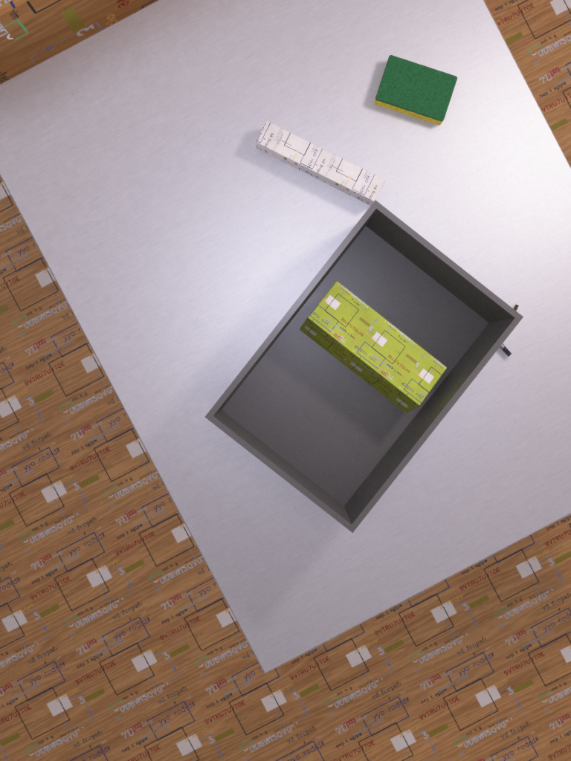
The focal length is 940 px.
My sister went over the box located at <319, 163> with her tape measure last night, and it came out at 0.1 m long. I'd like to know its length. 0.1 m.
